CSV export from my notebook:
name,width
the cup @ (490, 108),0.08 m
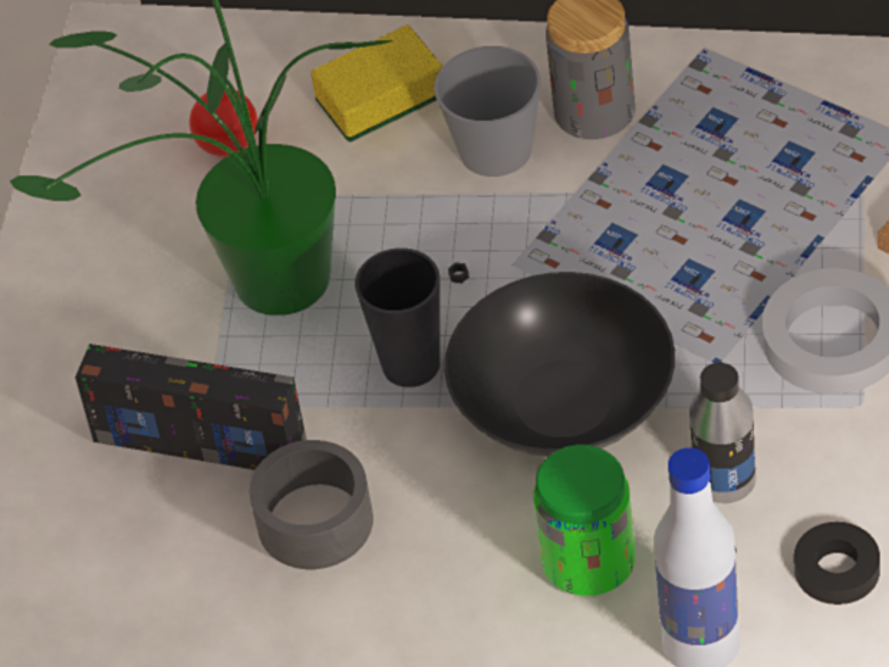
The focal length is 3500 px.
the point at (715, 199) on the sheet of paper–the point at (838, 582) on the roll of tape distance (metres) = 0.42
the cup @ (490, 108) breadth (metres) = 0.08
